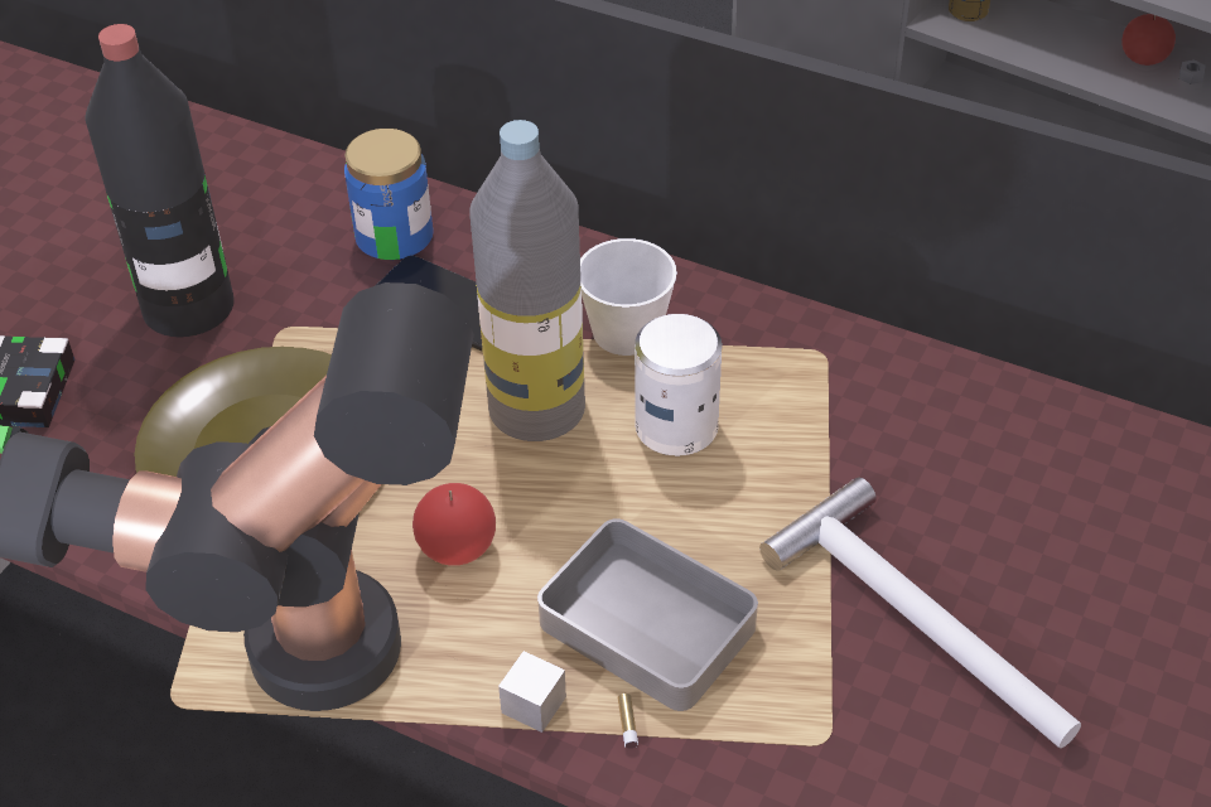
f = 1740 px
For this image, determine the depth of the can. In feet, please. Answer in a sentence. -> It's about 4.8 feet away.
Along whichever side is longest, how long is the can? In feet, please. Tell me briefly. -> Looks like 0.4 feet.
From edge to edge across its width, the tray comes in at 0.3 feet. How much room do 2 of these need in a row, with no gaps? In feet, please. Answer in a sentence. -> It works out to 0.6 feet.
